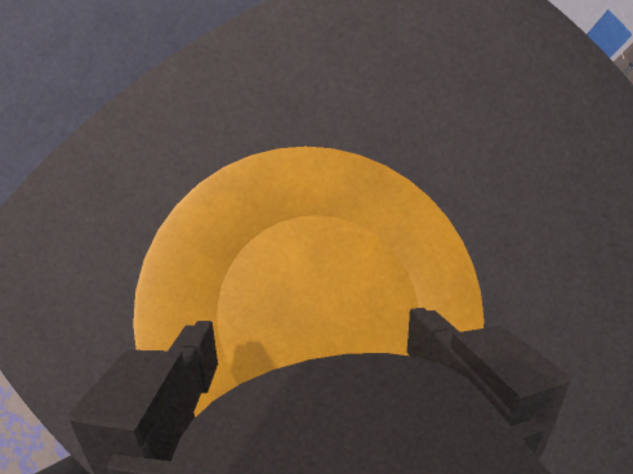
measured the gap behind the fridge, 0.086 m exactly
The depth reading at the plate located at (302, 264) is 0.213 m.
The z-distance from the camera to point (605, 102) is 0.45 m.
